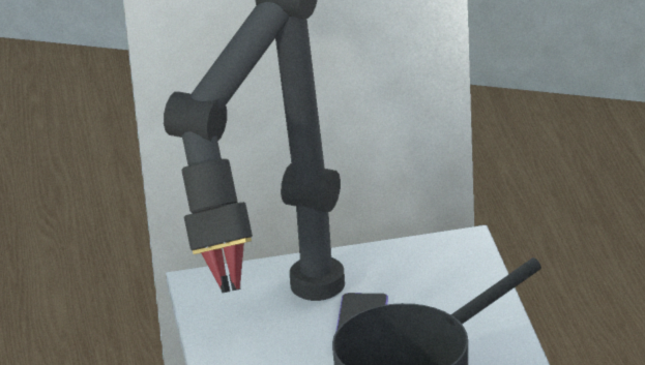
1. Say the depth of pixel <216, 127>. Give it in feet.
That's 12 feet.
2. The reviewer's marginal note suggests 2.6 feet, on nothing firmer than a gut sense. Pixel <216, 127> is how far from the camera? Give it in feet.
About 12 feet from the camera.
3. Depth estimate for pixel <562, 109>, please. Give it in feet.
It's roughly 20.5 feet from the lens.
